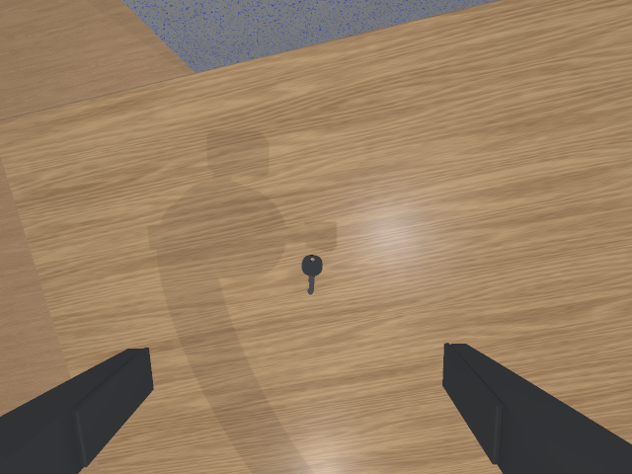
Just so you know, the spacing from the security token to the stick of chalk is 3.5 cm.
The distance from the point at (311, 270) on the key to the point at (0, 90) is 157.2 cm.
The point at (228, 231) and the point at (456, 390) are 22.7 cm apart.
